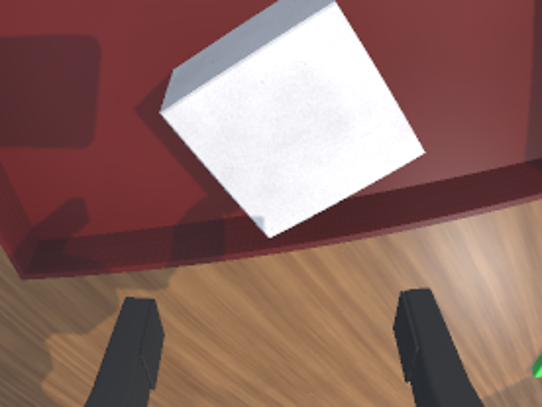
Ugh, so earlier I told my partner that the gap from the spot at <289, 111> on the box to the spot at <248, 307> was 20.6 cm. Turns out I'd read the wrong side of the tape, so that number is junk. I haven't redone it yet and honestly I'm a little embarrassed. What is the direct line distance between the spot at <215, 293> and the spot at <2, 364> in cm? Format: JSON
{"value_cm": 17.8}
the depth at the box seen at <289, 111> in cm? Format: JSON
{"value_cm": 16.3}
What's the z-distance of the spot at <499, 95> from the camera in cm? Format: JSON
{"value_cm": 20.5}
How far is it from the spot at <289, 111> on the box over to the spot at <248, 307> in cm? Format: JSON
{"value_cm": 14.8}
